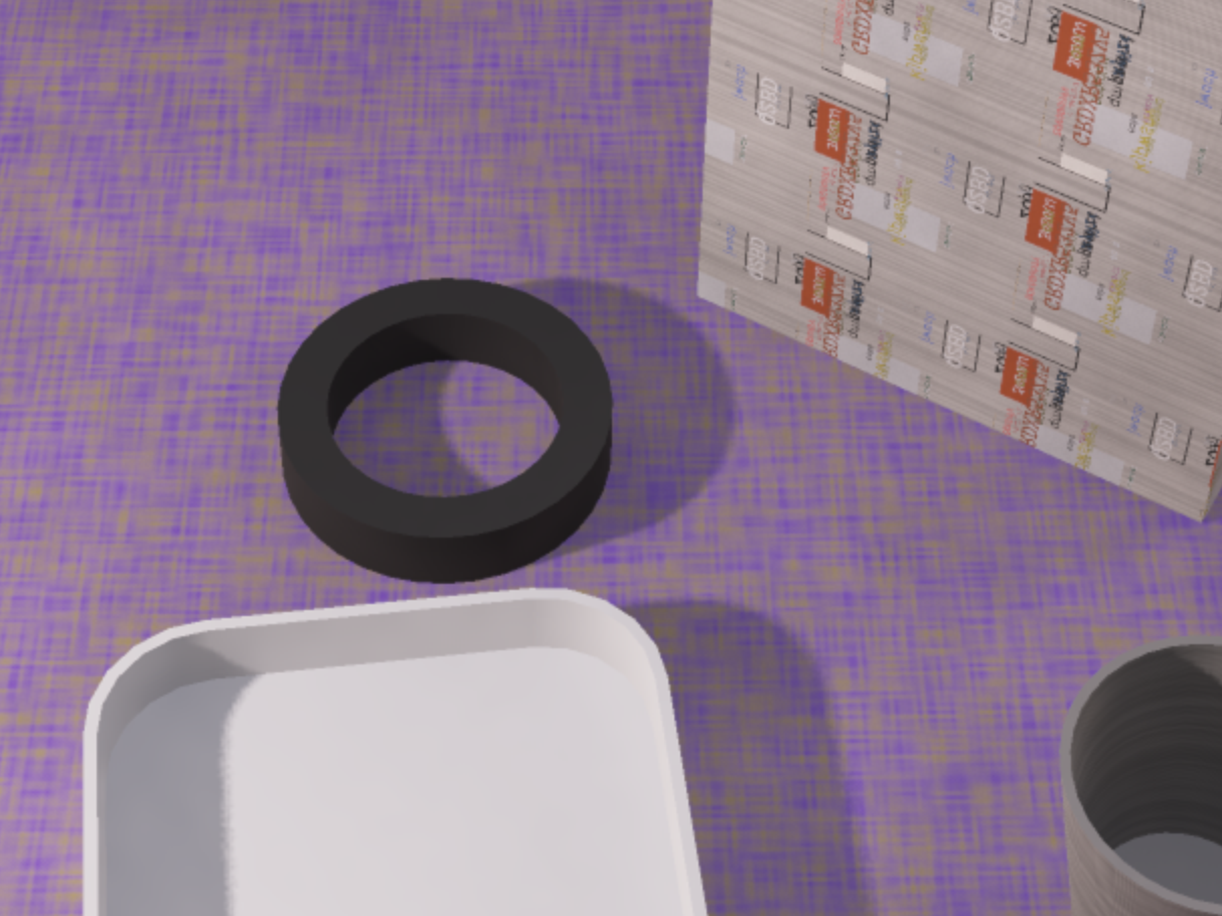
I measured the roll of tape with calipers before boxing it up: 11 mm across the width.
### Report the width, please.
Roughly 10.6cm. The 11 mm figure must have the wrong number or unit.

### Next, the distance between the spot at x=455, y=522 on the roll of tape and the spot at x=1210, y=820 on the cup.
approx. 24.5cm

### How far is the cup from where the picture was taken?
approx. 89cm

